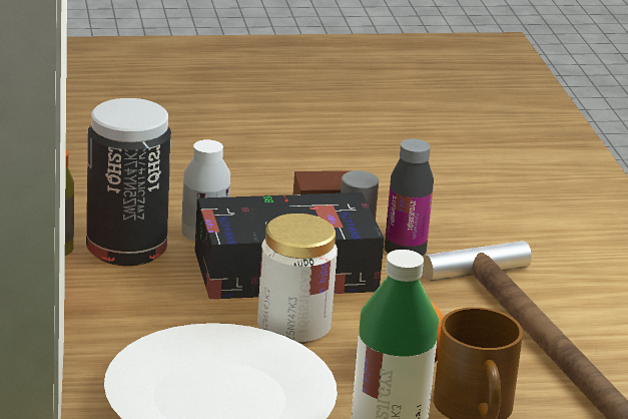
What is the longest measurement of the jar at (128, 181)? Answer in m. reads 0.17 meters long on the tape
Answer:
0.17 meters
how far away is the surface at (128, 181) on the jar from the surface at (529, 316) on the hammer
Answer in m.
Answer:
0.42 meters
